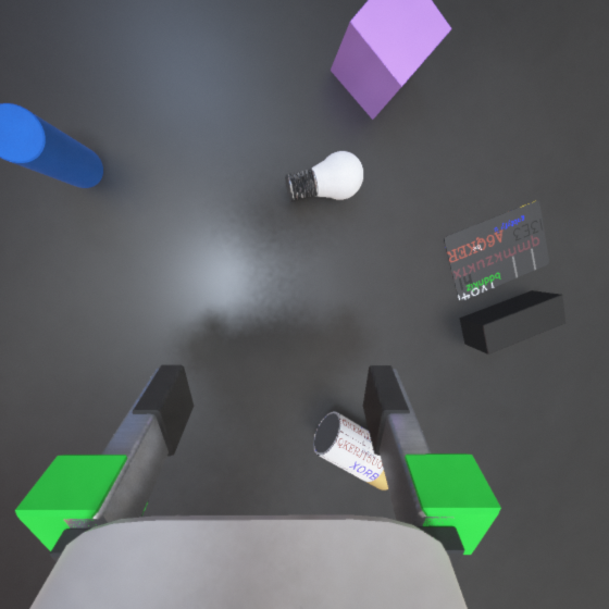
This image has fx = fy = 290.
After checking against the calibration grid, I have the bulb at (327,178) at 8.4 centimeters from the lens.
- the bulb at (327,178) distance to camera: 8.4 centimeters
